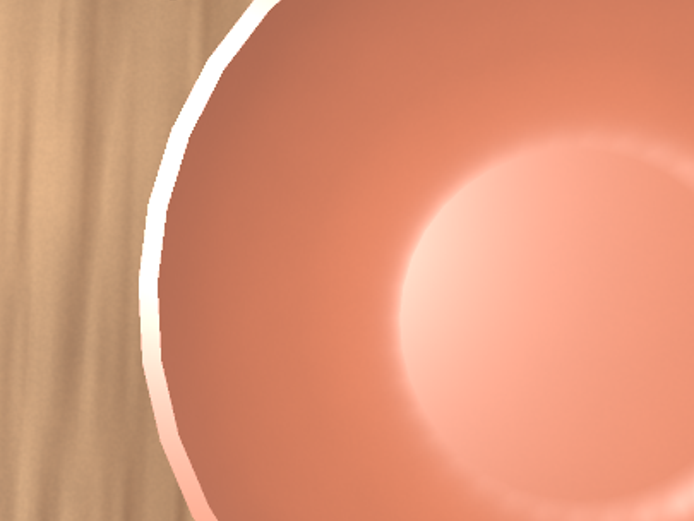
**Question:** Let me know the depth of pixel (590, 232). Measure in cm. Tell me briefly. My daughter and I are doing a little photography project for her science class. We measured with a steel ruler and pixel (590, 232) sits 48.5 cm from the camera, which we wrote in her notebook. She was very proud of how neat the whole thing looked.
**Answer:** 48.5 cm from the camera.

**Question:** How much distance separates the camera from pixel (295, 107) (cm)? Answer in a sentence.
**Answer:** It's 47 cm away.

